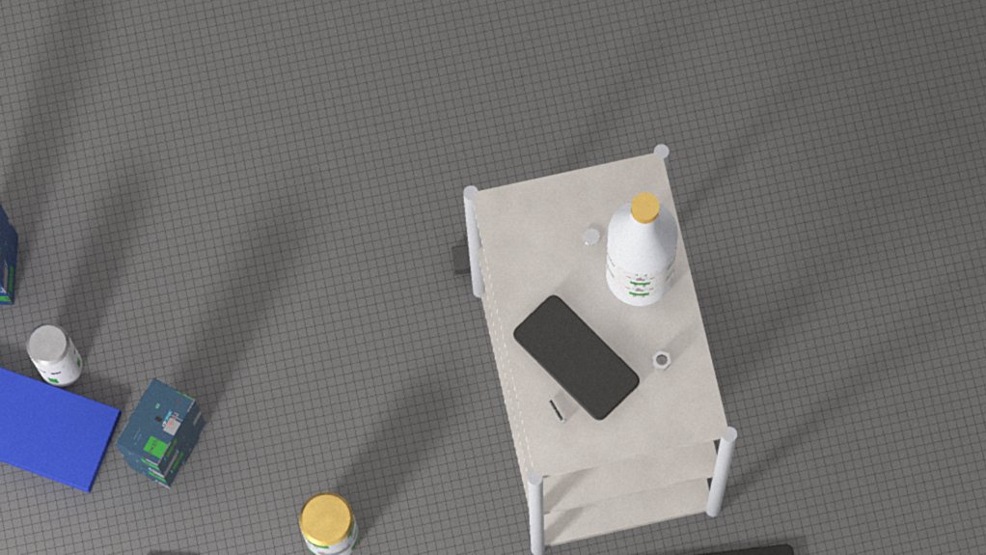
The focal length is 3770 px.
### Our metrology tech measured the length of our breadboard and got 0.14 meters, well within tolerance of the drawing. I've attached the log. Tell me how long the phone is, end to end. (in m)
It measures roughly 0.14 meters.

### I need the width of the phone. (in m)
I'd put it at 0.07 meters.

